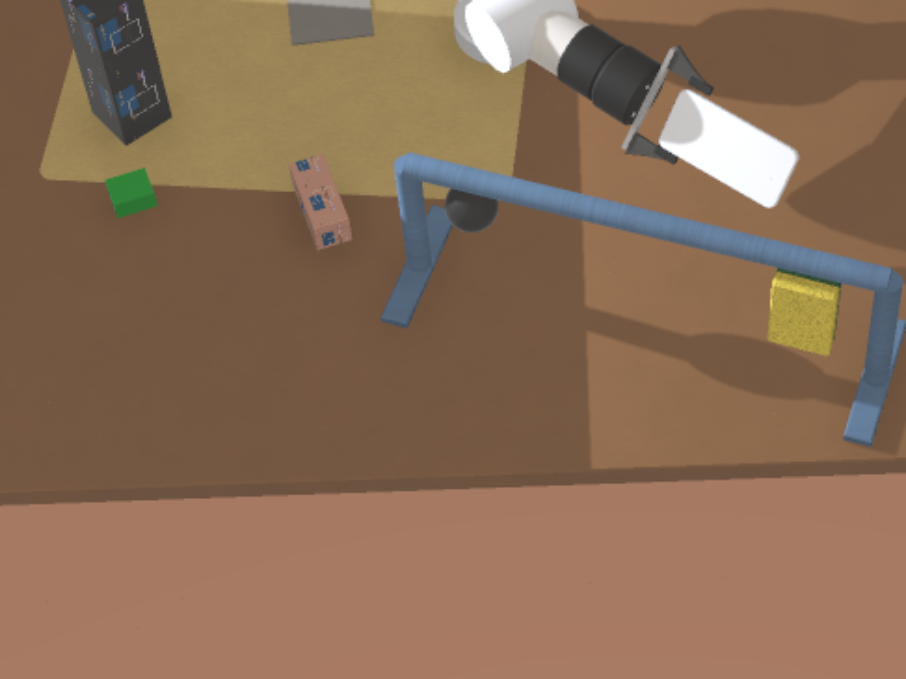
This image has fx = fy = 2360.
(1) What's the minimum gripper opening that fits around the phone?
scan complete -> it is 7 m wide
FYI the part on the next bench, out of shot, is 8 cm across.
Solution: It looks closer to 7 cm, so I'd double-check that 7 m.
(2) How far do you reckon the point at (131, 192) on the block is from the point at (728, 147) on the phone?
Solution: Around 67 cm, point to point.
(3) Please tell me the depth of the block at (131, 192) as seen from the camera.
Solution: Roughly 262 cm.
